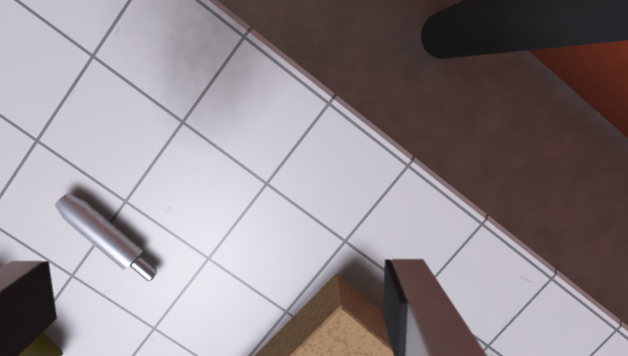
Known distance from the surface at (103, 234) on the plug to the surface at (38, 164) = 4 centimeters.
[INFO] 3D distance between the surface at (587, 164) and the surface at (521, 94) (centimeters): 21
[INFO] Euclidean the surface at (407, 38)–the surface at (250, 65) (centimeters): 71.9
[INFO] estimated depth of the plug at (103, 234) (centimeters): 17.1
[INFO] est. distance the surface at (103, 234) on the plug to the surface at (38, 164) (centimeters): 4
